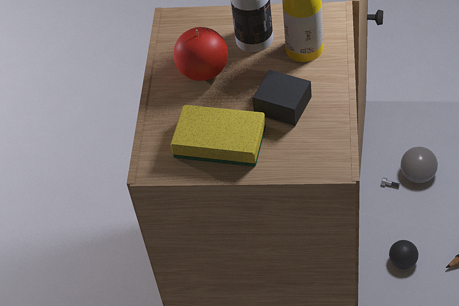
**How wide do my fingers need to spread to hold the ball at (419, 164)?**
Approximately 6.5 cm.

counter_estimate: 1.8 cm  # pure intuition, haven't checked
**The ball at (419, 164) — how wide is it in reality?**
That'd be about 6.5 cm.

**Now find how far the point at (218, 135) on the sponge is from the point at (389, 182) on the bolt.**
Close to 65.8 cm.

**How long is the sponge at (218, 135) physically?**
About 10.8 cm, I think.

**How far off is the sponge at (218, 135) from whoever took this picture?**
The sponge at (218, 135) sits about 113 cm away.

